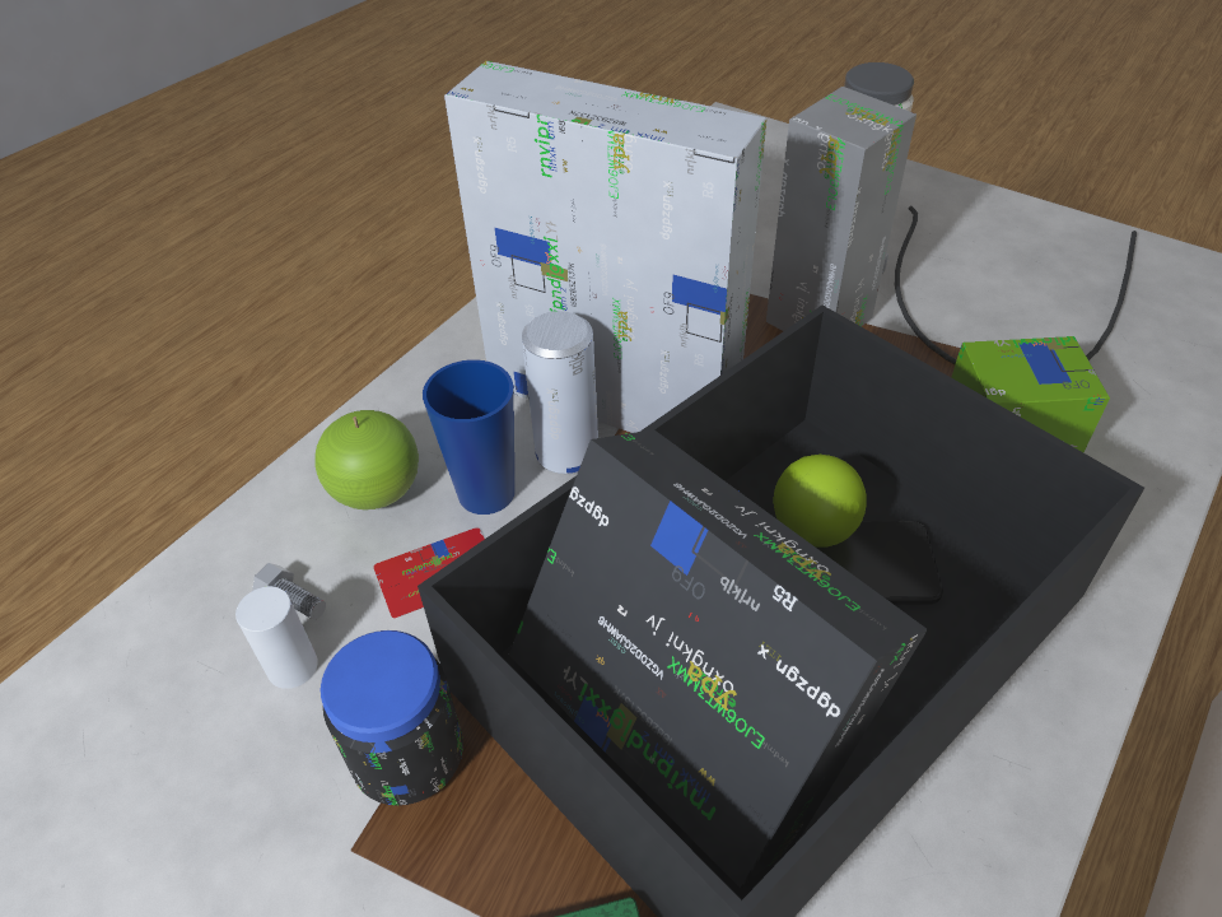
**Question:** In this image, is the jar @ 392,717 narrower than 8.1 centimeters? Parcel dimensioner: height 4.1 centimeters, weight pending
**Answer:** Yes.

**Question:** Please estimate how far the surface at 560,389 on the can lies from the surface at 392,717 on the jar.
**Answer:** 28.1 centimeters.

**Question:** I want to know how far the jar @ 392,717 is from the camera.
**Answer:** 55.3 centimeters.

